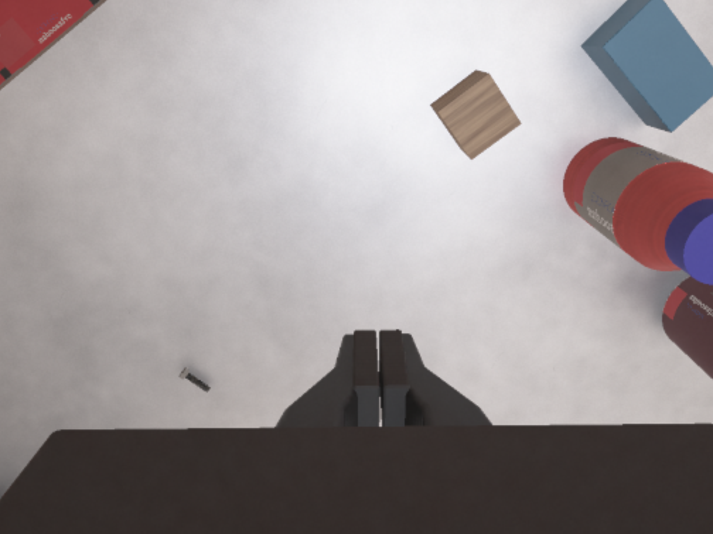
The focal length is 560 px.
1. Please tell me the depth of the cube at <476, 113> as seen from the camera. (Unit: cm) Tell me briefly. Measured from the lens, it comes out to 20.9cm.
20.9 cm, as you mentioned.
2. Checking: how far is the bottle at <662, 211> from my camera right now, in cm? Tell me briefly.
17.8 cm from the camera.
